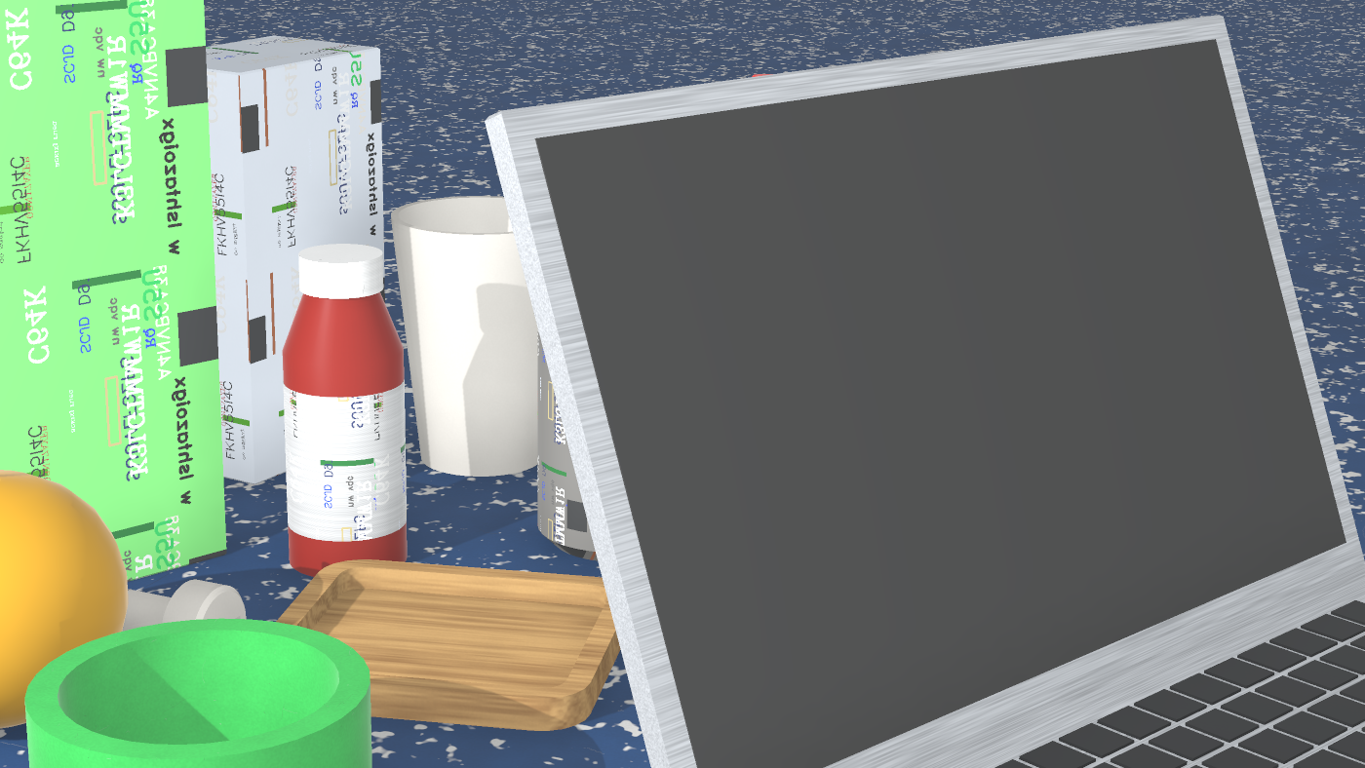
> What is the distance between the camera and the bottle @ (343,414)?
0.811 m
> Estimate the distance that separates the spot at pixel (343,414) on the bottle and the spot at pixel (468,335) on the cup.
0.117 m
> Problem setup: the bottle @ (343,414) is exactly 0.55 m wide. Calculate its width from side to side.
I think there's been a mix-up: it looks like 0.043 m, not 0.55 m.
